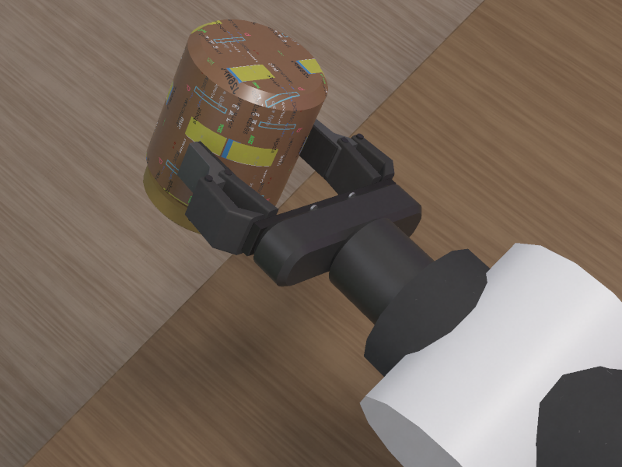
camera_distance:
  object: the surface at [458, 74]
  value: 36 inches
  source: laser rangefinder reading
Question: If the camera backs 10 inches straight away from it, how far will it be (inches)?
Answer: That comes to 46 inches.

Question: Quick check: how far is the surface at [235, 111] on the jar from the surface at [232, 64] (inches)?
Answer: The vector from the surface at [235, 111] on the jar to the surface at [232, 64] has a length of 1 inch.

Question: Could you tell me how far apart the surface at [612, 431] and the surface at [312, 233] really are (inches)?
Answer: A straight line from the surface at [612, 431] to the surface at [312, 233] would be 7 inches long.

